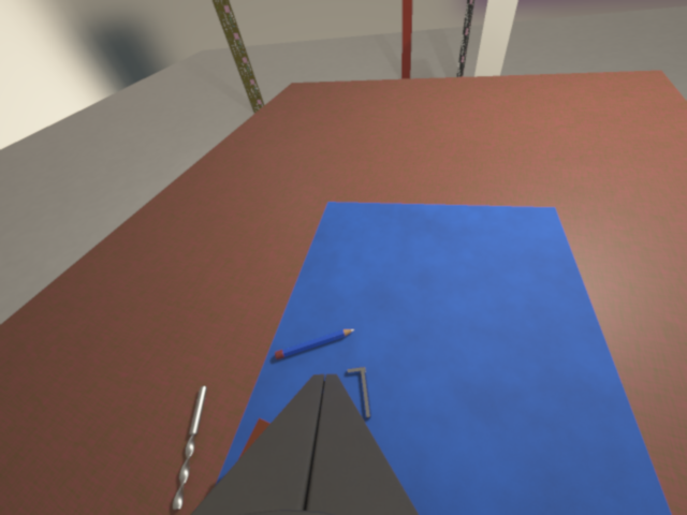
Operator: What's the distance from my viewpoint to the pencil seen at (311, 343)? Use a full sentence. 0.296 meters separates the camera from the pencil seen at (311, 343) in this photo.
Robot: The range from the camera to the pencil seen at (311, 343) is 0.296 meters.
